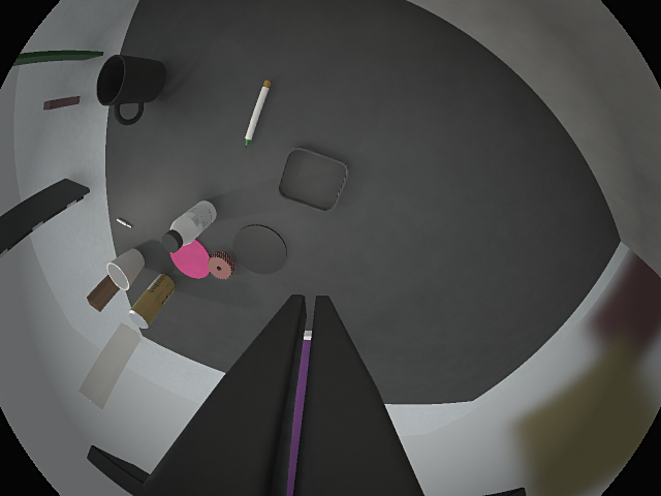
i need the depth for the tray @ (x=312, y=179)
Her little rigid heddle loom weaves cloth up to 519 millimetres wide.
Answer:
322 millimetres
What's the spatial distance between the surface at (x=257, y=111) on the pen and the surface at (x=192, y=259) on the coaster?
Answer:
309 millimetres
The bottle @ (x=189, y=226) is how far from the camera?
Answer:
281 millimetres
